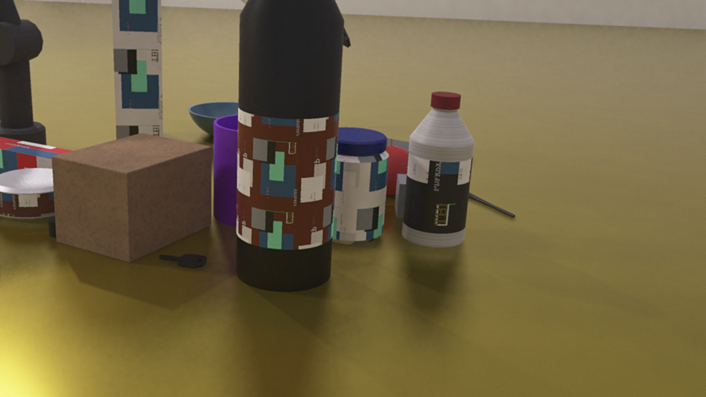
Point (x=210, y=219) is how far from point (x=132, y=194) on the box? A string stretched from point (x=132, y=194) on the box to point (x=210, y=219) would measure 133 millimeters.
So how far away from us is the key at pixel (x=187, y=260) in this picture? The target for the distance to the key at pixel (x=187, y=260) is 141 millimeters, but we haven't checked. Measured from the camera, the key at pixel (x=187, y=260) is 745 millimeters away.
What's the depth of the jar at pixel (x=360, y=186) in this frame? The jar at pixel (x=360, y=186) is at a depth of 796 millimeters.
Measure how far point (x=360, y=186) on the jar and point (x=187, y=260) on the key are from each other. Measured in 3D, the distance from point (x=360, y=186) on the jar to point (x=187, y=260) on the key is 184 millimeters.
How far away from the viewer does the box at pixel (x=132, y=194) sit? In camera coordinates, the box at pixel (x=132, y=194) has a depth of 726 millimeters.
